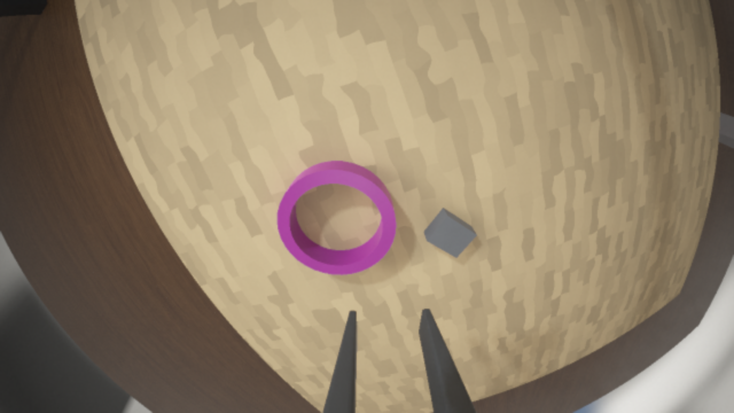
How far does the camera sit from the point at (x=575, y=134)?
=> 21.4 cm
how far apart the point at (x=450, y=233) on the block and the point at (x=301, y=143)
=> 14.6 cm
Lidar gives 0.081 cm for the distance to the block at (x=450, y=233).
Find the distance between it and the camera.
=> Roughly 24 cm. The 0.081 cm figure must have the wrong number or unit.
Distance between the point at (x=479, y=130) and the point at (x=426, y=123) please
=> 4.6 cm
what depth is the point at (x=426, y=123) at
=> 21.6 cm
